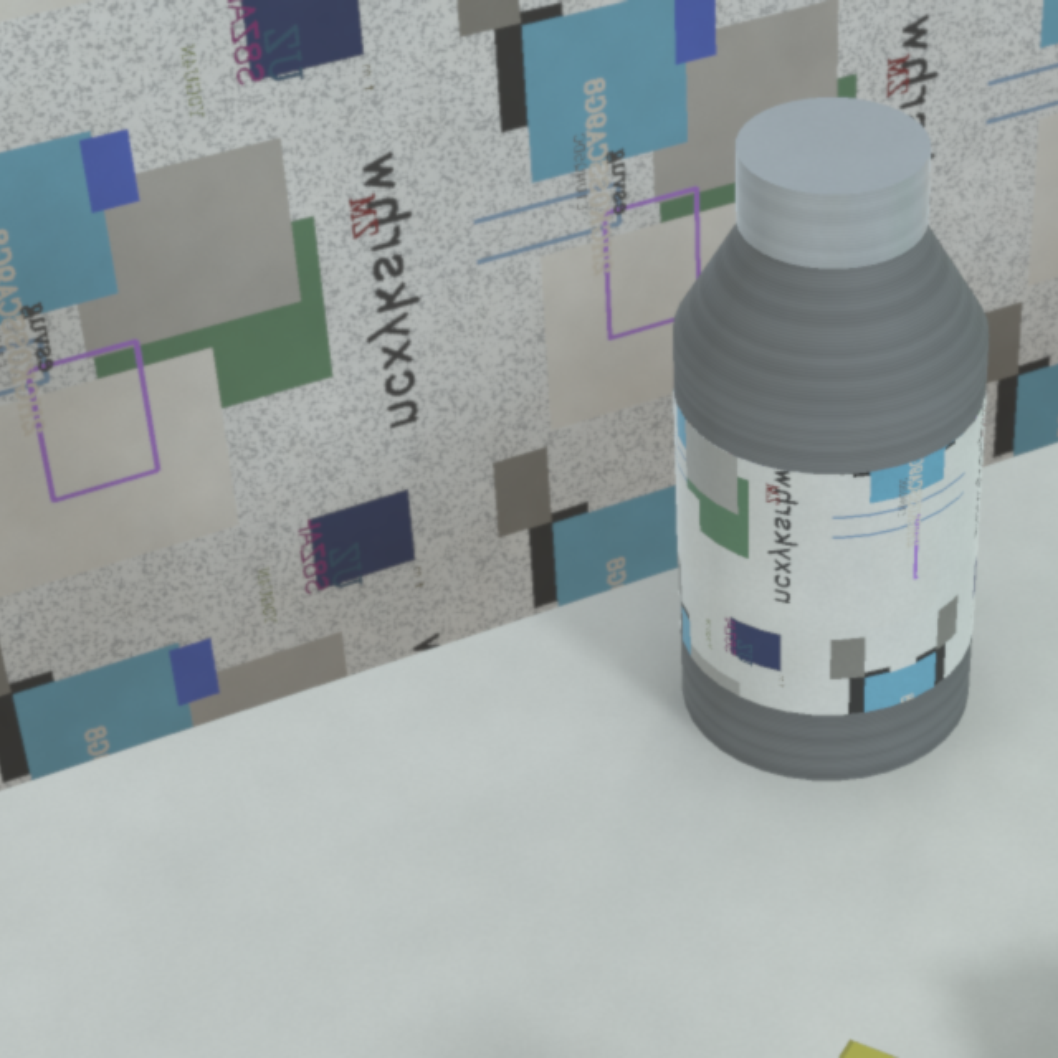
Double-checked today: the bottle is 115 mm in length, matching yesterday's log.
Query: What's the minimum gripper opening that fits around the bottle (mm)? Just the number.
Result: 49
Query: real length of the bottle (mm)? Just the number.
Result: 115
